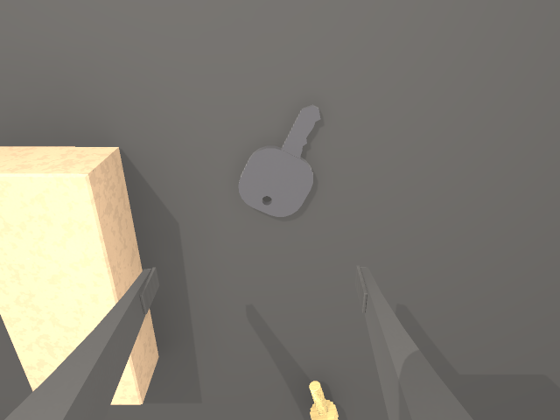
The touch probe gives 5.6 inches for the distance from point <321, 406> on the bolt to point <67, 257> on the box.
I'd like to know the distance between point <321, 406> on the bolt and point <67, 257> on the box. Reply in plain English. Straight-line distance, point <321, 406> on the bolt to point <67, 257> on the box: 5.6 inches.
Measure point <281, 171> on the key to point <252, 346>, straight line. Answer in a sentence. Taking depth into account, point <281, 171> on the key and point <252, 346> are 3.8 inches apart.
